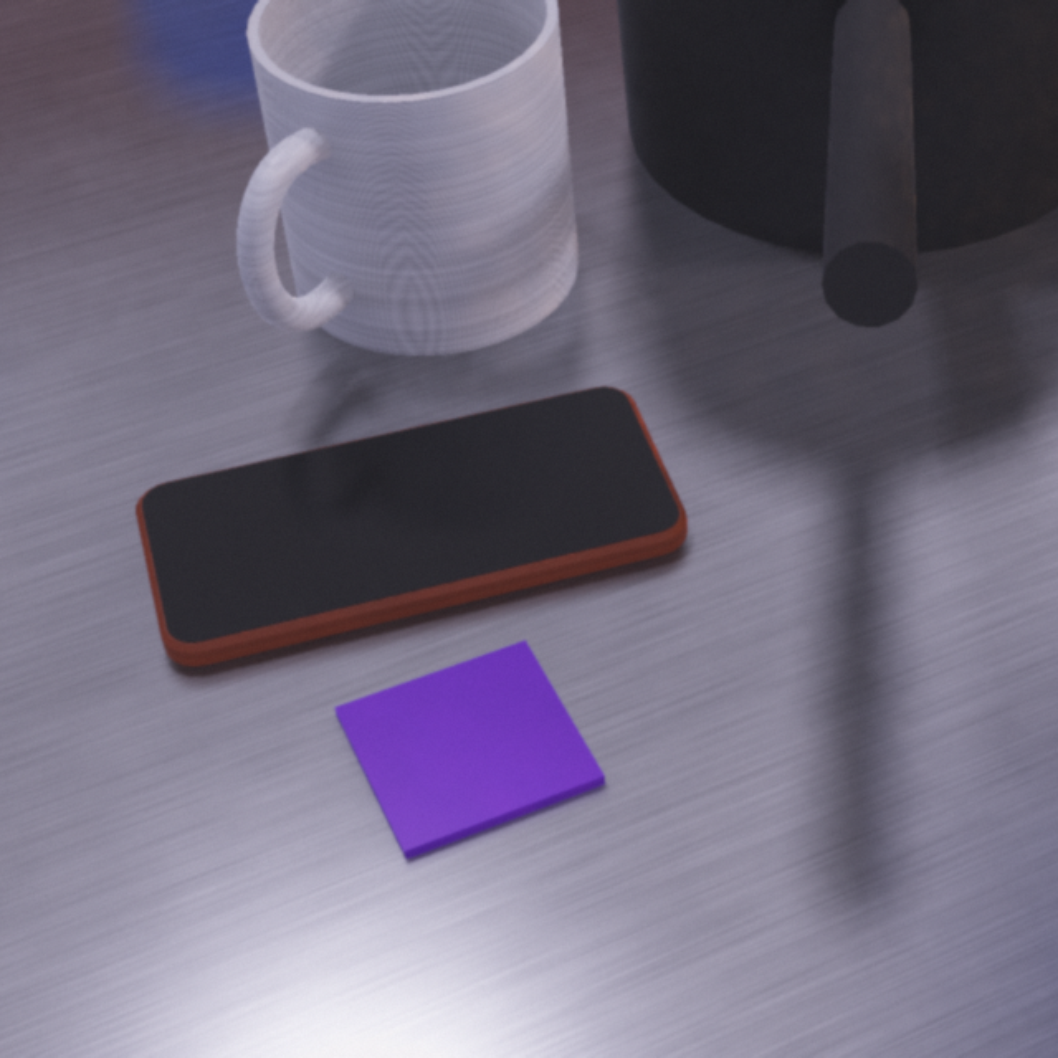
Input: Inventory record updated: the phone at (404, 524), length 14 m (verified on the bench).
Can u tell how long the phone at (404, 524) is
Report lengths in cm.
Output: That 14 m doesn't fit this picture. I'd estimate 14.2 cm.
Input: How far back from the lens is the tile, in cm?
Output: roughly 56.5 cm
